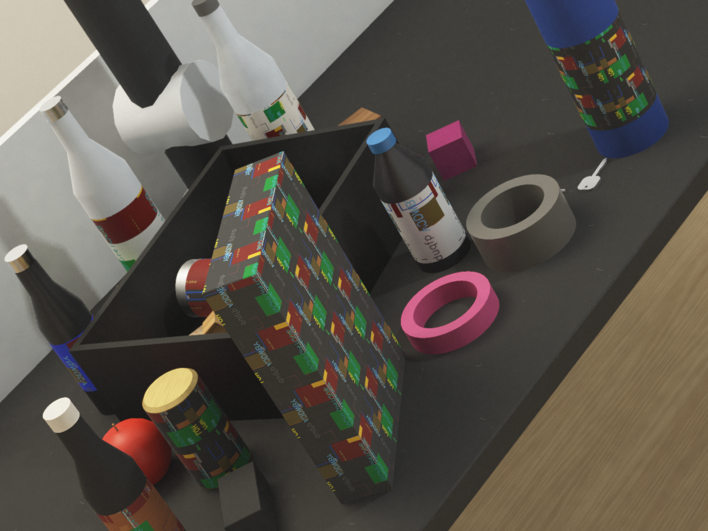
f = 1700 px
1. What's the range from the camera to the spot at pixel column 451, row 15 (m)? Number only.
2.45
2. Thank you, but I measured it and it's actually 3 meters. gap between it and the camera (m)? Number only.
3
